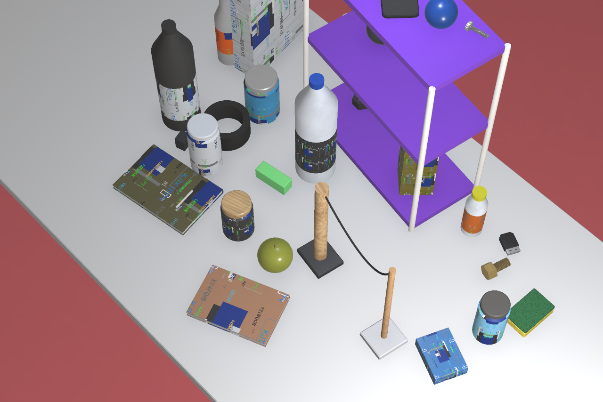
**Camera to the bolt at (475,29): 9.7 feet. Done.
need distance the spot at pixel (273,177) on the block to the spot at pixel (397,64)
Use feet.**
1.6 feet

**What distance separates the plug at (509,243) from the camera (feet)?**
11.1 feet

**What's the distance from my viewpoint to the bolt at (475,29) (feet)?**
9.7 feet

